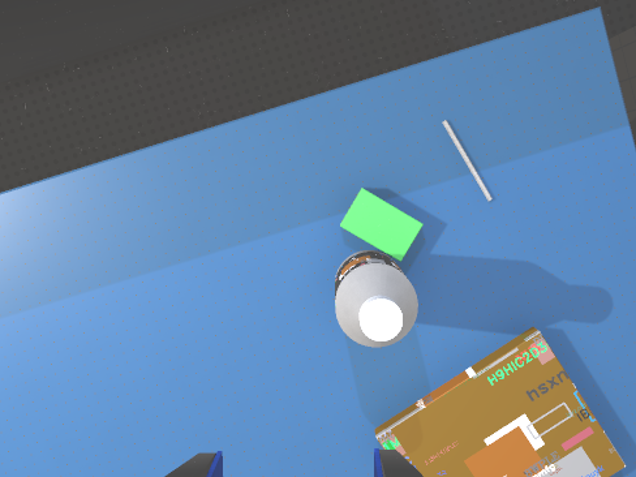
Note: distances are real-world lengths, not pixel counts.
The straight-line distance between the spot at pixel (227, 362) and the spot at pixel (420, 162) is 25.8 cm.
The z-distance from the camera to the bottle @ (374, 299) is 43.4 cm.
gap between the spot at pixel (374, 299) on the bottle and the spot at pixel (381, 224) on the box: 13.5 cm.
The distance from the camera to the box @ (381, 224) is 55.7 cm.
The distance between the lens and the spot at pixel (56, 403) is 60.1 cm.
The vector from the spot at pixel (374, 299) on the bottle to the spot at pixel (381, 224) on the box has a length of 13.5 cm.
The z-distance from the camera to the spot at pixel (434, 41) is 137.1 cm.
